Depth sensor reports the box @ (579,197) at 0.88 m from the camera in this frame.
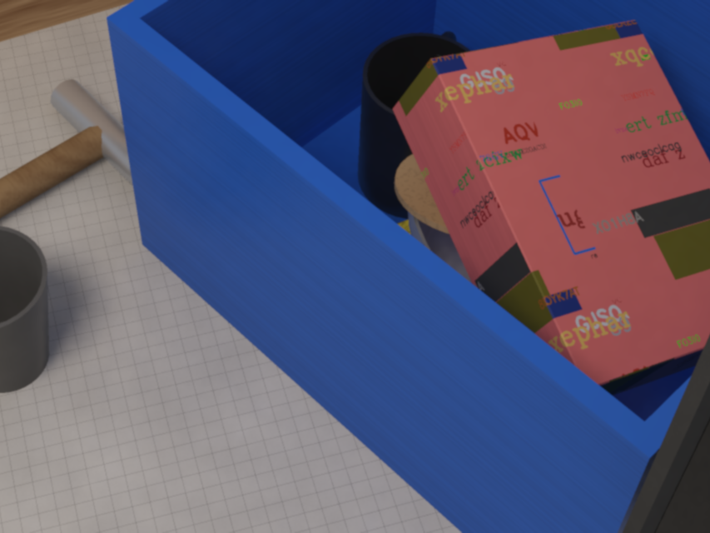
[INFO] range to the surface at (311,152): 1.18 m
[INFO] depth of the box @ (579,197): 0.88 m
